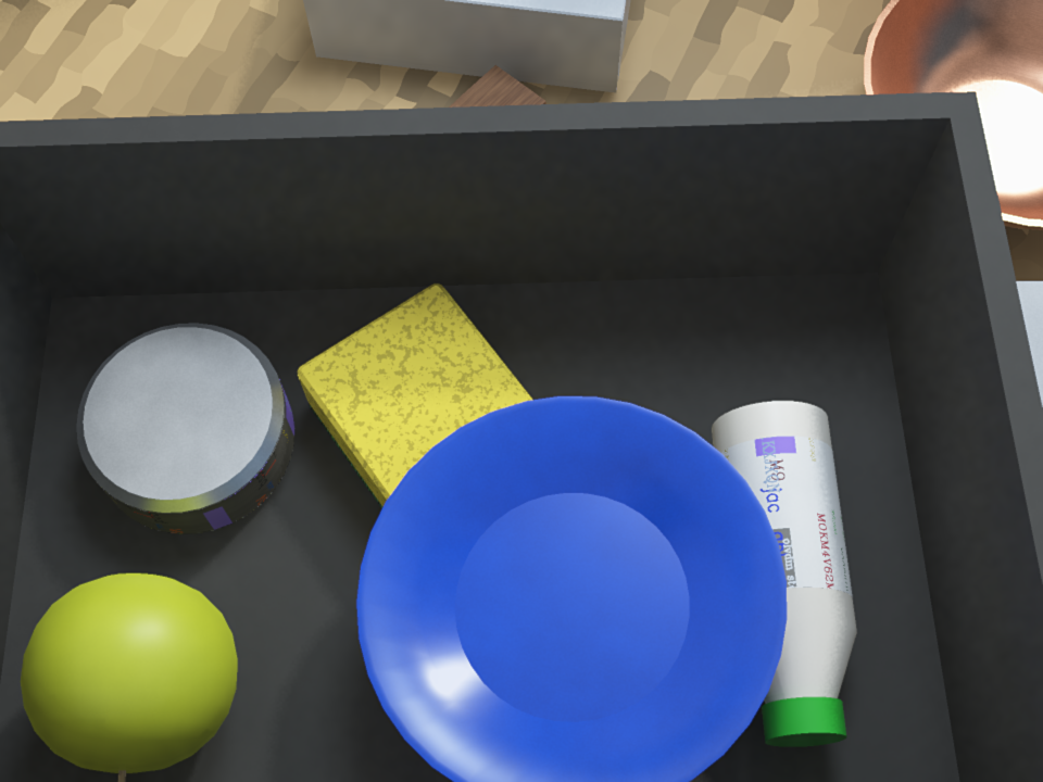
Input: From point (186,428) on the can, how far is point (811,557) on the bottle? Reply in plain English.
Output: About 25.3 centimetres.
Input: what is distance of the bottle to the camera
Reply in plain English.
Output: Roughly 50.1 centimetres from the viewpoint.
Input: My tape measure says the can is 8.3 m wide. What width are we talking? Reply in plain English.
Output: I think there's been a mix-up: it looks like 8.3 centimetres, not 8.3 m.
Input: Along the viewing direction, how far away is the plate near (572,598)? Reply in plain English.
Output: Roughly 50.1 centimetres from the viewpoint.
